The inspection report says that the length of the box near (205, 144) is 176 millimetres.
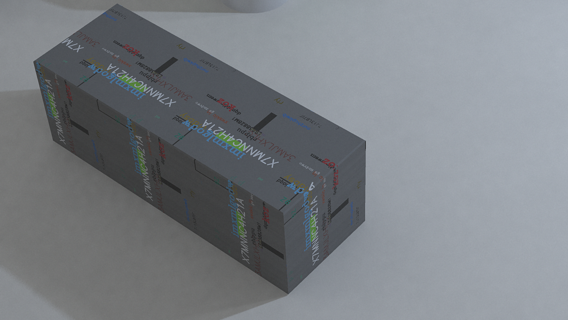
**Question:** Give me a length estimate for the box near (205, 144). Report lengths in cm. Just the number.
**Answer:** 17.6

